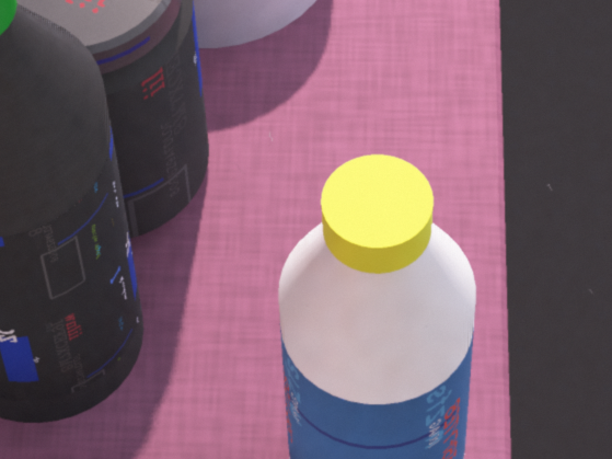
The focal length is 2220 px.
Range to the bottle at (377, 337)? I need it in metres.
0.613 m
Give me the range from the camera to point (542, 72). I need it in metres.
1.892 m
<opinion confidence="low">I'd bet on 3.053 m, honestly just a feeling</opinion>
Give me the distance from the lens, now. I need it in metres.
1.892 m
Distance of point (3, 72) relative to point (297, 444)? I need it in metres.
0.153 m
